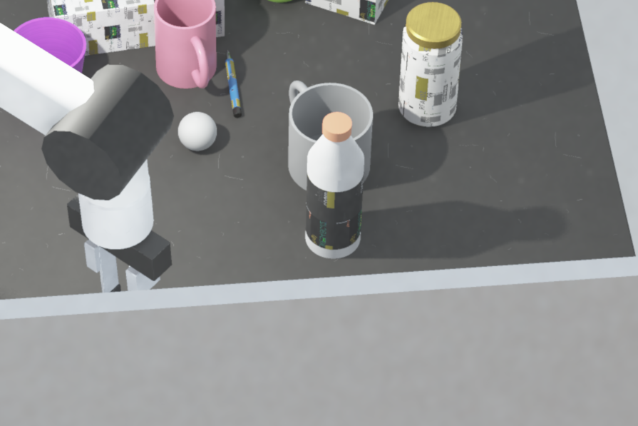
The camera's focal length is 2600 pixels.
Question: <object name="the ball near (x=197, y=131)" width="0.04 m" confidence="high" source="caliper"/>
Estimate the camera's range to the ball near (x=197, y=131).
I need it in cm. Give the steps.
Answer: Actual span ≈ 4.0 cm (from the question)
Endpoints: (178, 131), (216, 131)
Apparent span = 216 − 178 = 38 px
Distance = focal length × actual span / apparent span = 2600 × 4.0 / 38 = 273.7 cm
